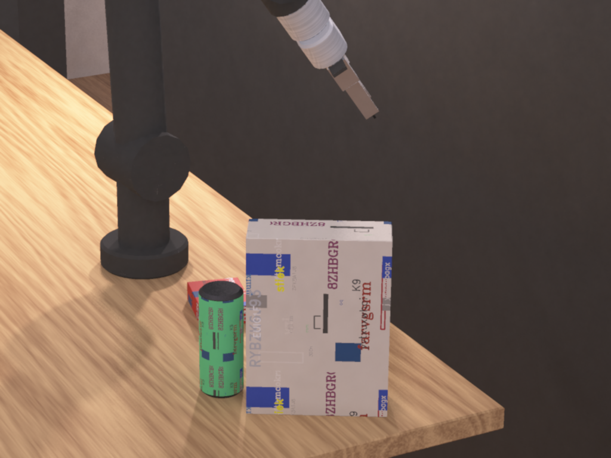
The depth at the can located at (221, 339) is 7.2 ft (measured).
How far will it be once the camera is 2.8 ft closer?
It works out to 4.4 ft.
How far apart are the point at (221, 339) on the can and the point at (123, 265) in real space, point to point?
1.3 ft
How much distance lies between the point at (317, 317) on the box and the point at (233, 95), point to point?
4.9 ft
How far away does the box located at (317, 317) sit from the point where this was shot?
7 ft from the camera.
